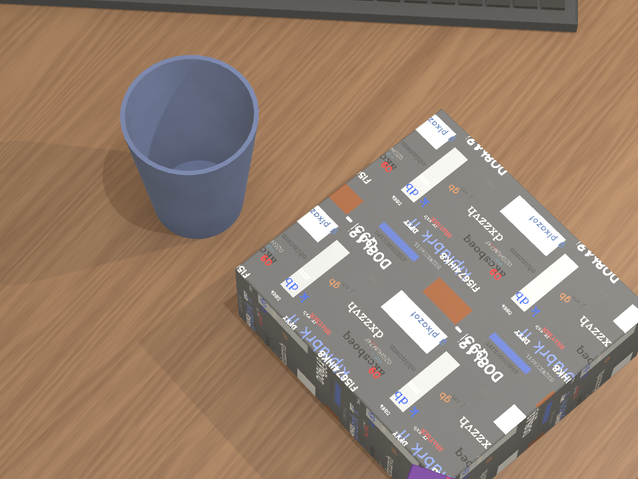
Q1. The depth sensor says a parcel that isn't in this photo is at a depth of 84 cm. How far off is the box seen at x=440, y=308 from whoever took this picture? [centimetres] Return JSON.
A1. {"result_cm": 127}

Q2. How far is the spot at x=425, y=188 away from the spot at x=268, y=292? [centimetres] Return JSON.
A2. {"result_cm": 12}

